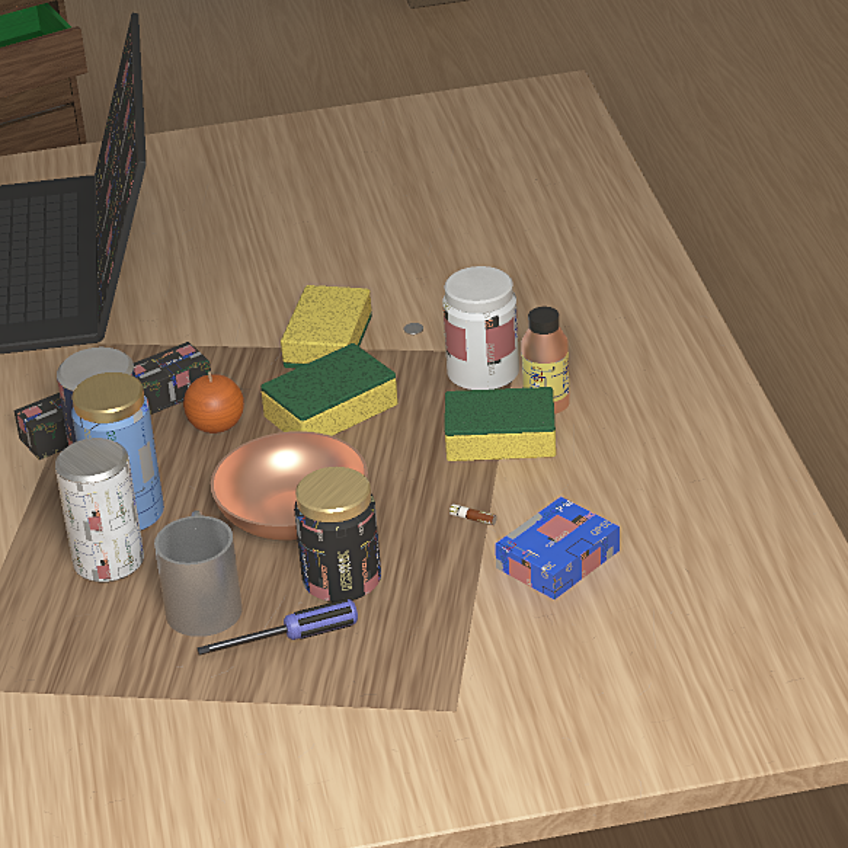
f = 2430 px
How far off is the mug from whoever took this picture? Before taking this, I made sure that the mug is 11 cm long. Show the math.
Physical size = 11.0 cm (your figure)
Edges: (189, 516), (207, 634)
Size in the image = √((207 - 189)² + (634 - 516)²) = 119 px
Depth = focal length · physical size / size in the image = 2430 · 11.0 / 119 = 224.6 cm
